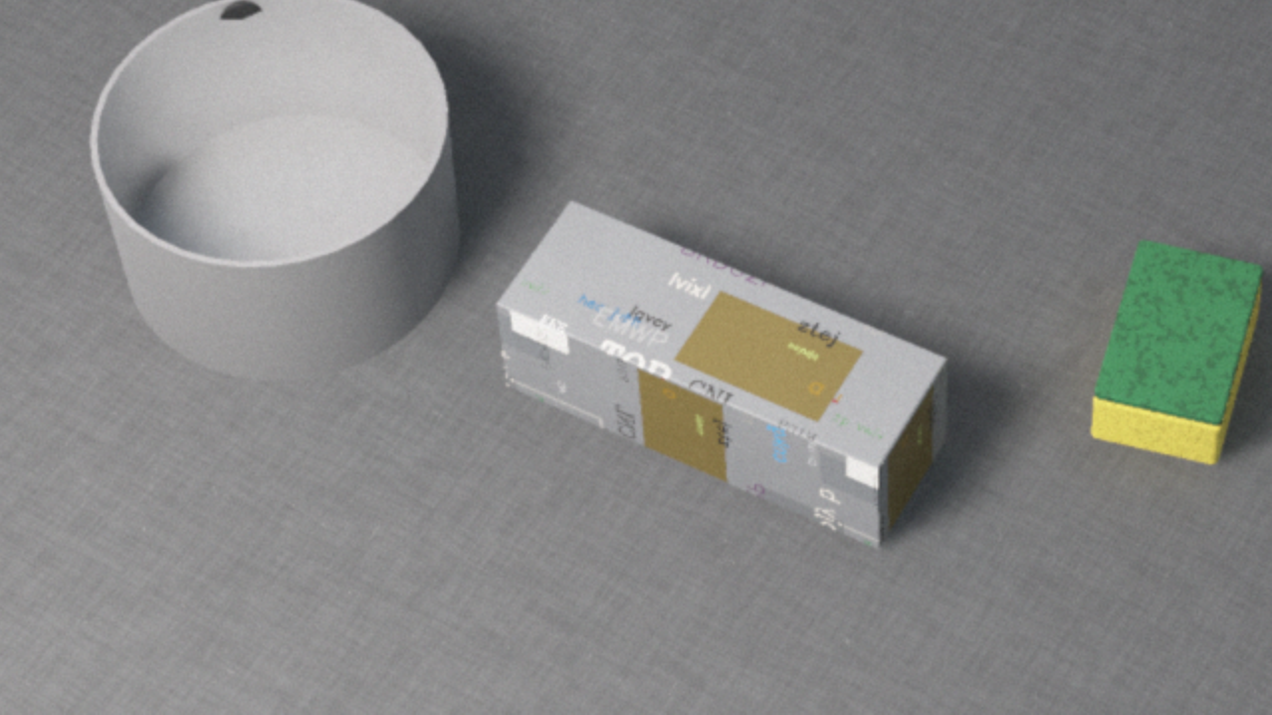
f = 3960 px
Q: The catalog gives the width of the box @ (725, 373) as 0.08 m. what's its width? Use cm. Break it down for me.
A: Physical size ≈ 8.0 cm (given)
Answer: 8.0 cm
